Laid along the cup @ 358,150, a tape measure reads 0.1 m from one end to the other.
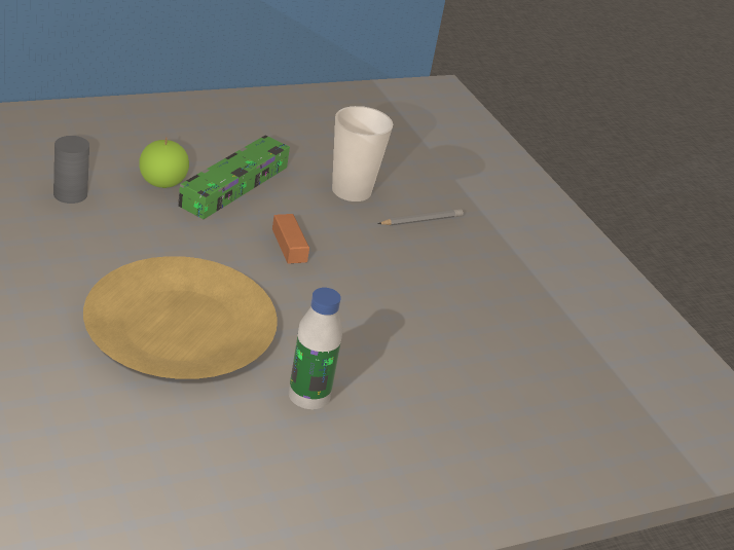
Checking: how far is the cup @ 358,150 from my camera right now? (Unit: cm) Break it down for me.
True span = 10.0 cm (your figure)
Endpoints: (358, 200), (364, 107)
Apparent span = sqrt((364 - 358)^2 + (200 - 107)^2) = 93 px
Focal length ≈ 1210 px
Depth = focal length * true span / apparent span = 1210 * 10.0 / 93 = 130.1 cm
